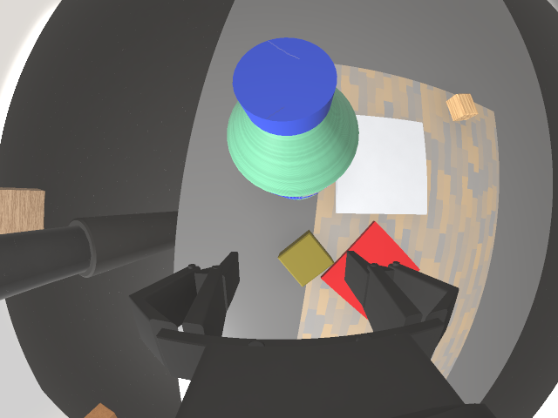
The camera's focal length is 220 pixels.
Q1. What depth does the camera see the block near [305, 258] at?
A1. Around 191 mm.

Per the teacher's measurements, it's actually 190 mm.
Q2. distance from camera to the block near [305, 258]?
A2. 190 mm.

